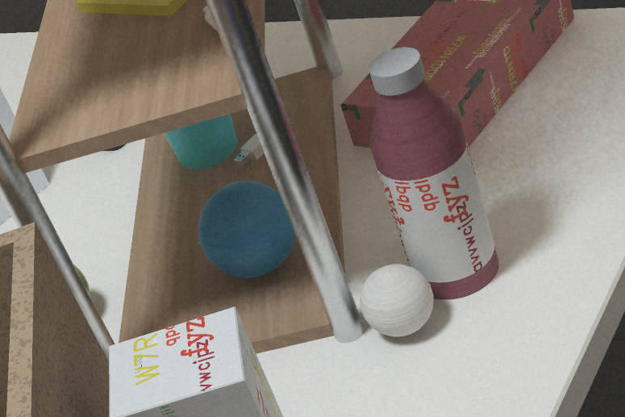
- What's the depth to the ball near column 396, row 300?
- 803 millimetres
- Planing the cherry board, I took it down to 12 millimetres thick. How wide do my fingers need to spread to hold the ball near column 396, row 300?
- 44 millimetres
